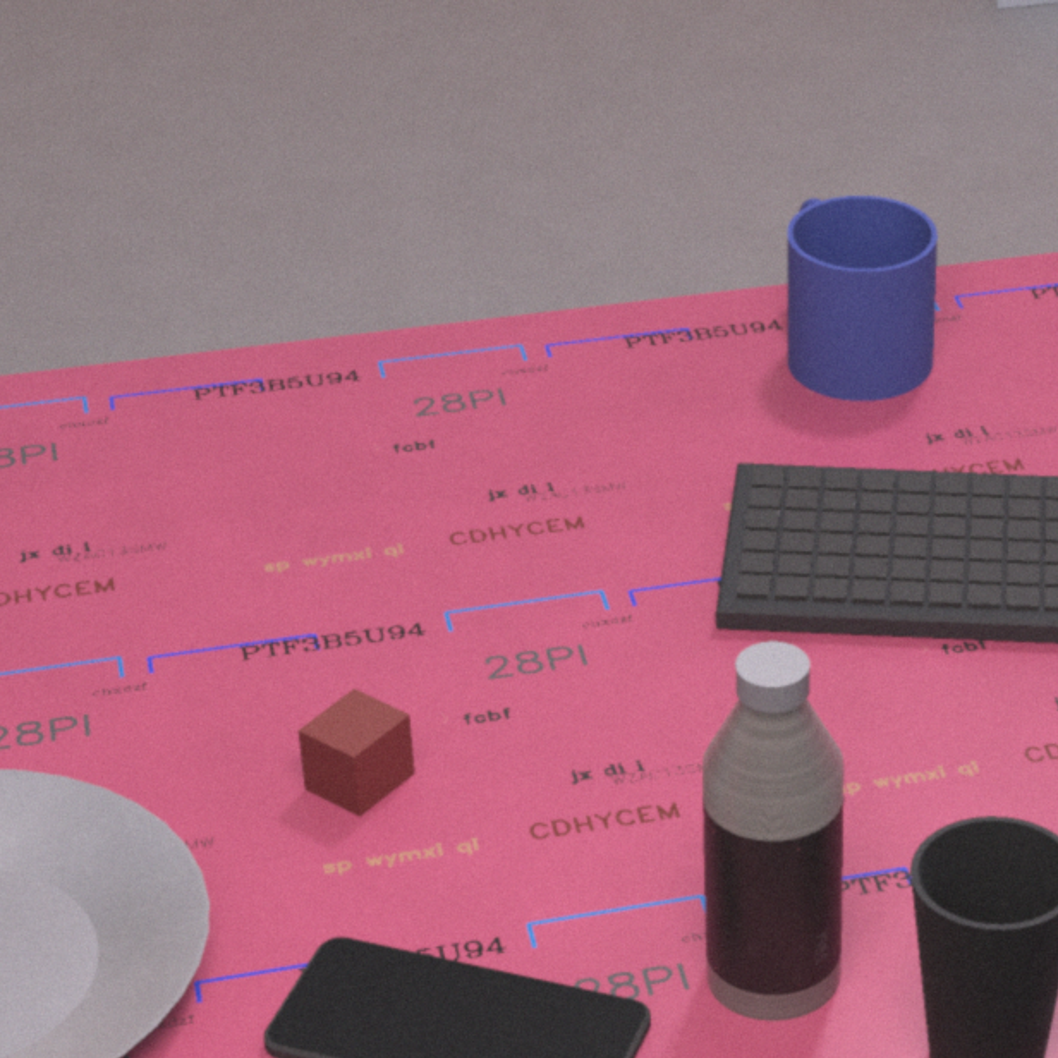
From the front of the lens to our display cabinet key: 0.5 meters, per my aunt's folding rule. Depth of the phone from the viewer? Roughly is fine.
About 1.4 meters.

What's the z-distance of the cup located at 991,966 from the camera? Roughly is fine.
About 1.3 meters.

